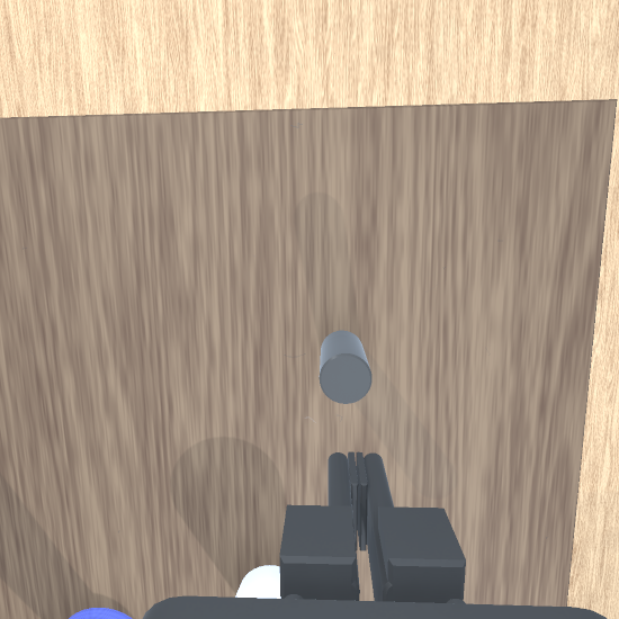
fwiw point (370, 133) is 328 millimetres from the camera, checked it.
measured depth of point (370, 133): 328 millimetres
